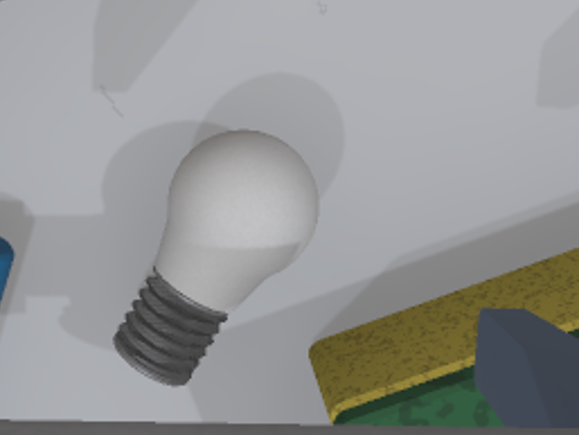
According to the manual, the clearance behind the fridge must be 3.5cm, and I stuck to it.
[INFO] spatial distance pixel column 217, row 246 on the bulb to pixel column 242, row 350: 4cm.
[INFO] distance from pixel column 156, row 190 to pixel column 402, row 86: 5.1cm.
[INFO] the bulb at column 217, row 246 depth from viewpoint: 16.5cm.
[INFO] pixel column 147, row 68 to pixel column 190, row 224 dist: 3.5cm.
